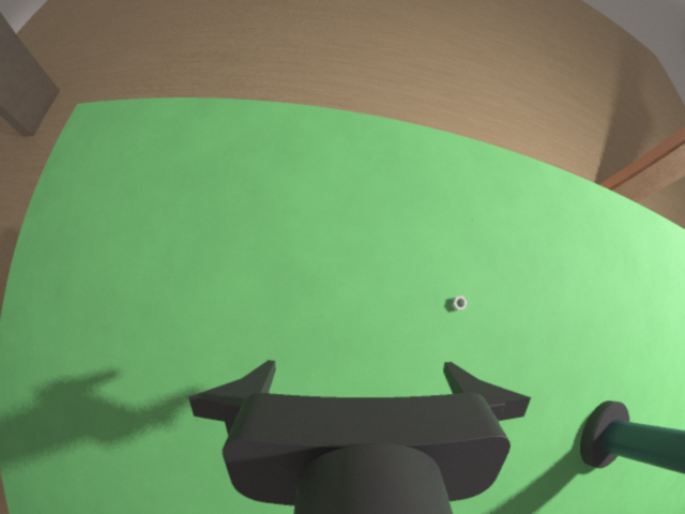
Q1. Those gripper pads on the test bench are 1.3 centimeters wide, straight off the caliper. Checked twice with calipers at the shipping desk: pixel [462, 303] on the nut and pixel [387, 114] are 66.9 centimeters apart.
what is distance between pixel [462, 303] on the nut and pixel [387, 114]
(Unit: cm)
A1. 66.9

